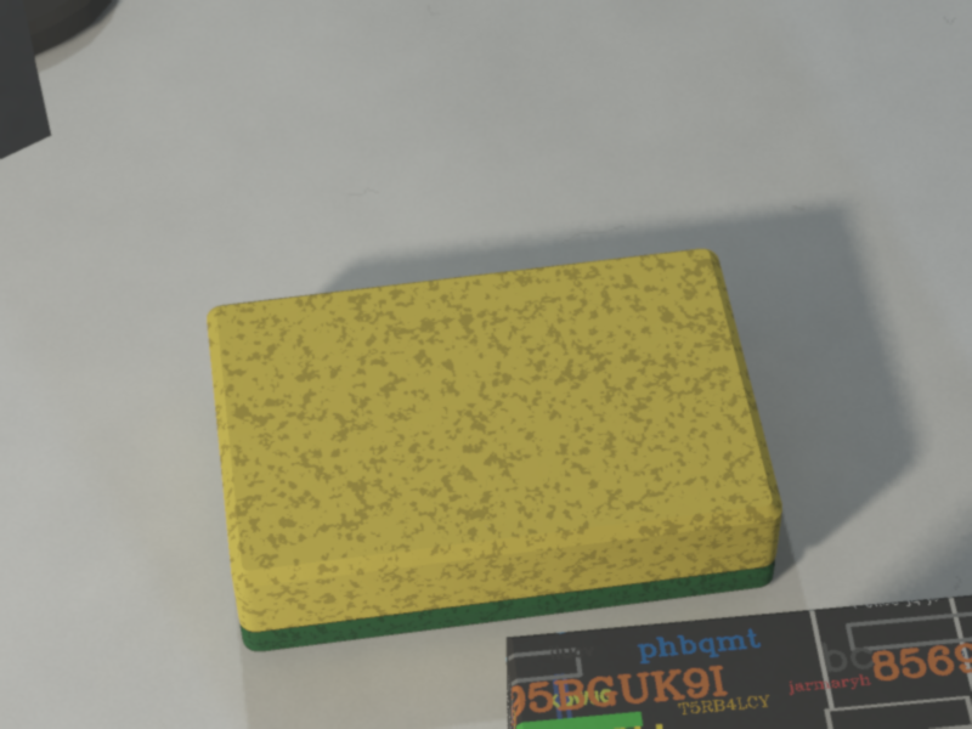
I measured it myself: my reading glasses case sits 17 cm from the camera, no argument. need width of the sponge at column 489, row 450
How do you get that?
Distance ≈ 46.7 cm
Endpoints: (473, 275), (516, 619)
Size in pixels = sqrt((516 - 473)^2 + (619 - 275)^2) = 347 px
Focal length ≈ 2580 px
True size = distance * size in pixels / focal length = 46.7 * 347 / 2580 = 6.3 cm
